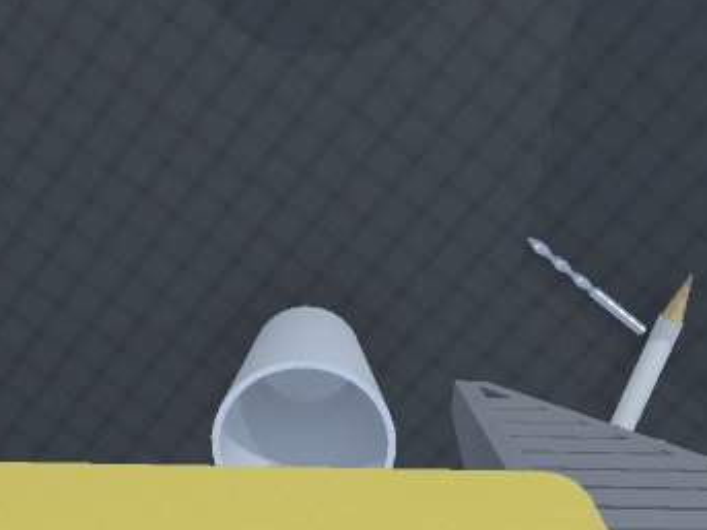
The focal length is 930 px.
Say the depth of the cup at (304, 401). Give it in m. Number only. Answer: 0.438
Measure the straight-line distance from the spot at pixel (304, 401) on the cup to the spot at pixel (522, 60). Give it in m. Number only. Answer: 0.181
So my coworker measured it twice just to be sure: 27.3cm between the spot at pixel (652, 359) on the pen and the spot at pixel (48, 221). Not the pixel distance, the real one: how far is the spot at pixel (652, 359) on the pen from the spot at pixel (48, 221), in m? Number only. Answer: 0.273
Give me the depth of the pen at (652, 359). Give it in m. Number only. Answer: 0.422
